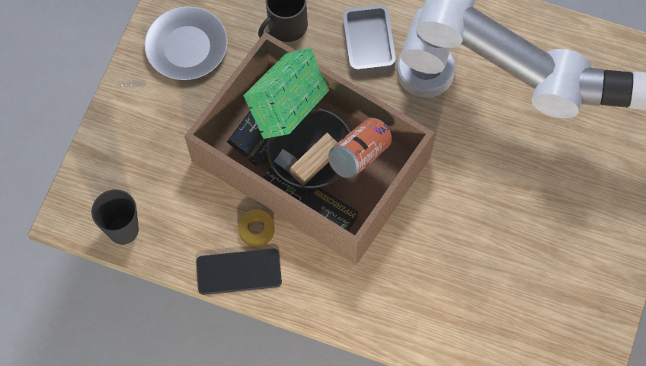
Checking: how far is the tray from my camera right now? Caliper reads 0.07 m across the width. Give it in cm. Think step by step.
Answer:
Real size = 7.0 cm (from the question)
Endpoints: (345, 43), (391, 37)
Size in the image = sqrt((391 - 345)^2 + (43 - 37)^2) = 46 px
Focal length: about 1280 px
Depth = focal length * real size / size in the image = 1280 * 7.0 / 46 = 194.8 cm
